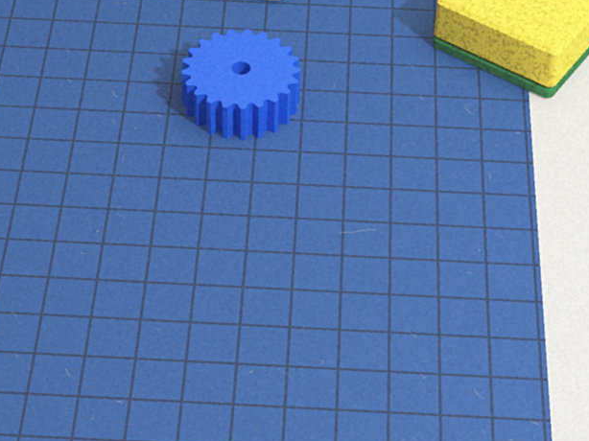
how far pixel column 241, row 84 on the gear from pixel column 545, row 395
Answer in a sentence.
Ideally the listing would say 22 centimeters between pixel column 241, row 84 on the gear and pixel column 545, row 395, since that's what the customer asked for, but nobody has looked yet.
The 3D distance between pixel column 241, row 84 on the gear and pixel column 545, row 395 comes to 19.5 centimeters.
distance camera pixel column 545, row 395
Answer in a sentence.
The camera is separated from pixel column 545, row 395 by 69.5 centimeters.
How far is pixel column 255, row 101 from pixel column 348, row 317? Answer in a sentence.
Measured point to point, pixel column 255, row 101 and pixel column 348, row 317 are 11.4 centimeters apart.
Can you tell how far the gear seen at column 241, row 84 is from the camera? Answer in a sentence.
The gear seen at column 241, row 84 sits 78.3 centimeters from the camera.
